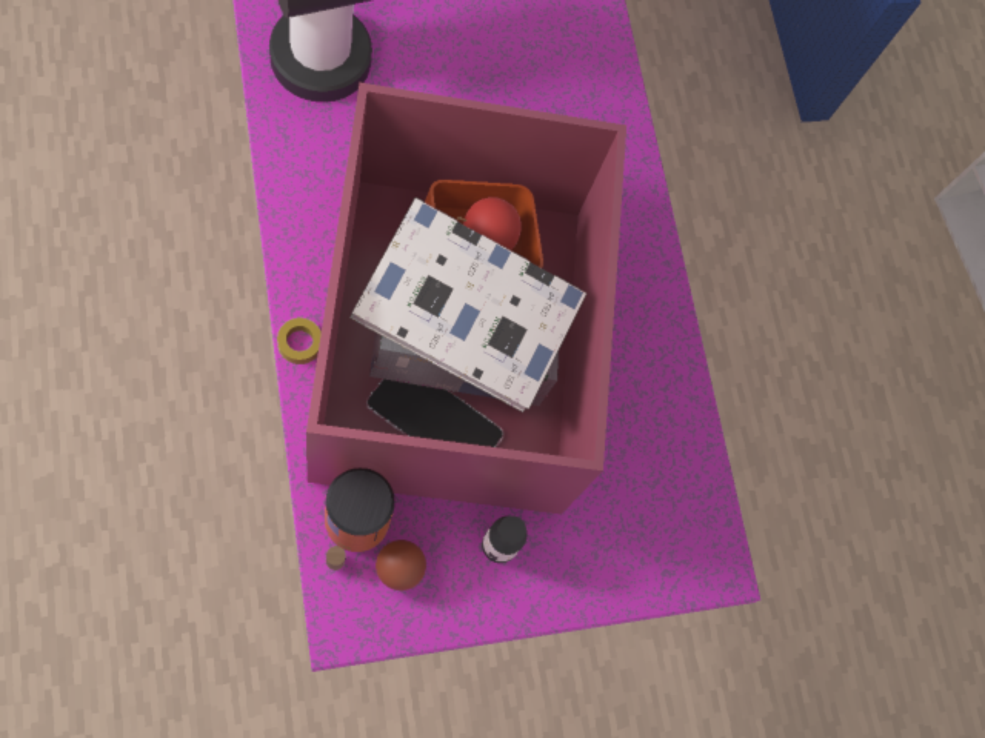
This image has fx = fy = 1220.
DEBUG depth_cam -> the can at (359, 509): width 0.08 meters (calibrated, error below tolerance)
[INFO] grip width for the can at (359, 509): 0.08 meters.
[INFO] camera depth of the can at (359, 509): 1.45 meters.
